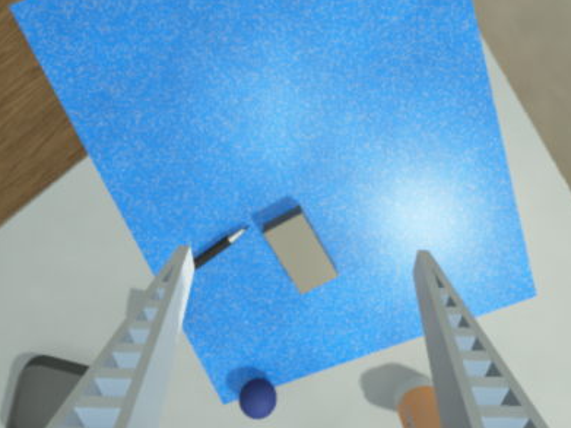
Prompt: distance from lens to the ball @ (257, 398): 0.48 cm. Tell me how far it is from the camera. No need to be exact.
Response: About 0.48 m, going by the photo. Is 0.48 cm a typo?

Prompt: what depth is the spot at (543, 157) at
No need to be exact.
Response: roughly 0.43 m

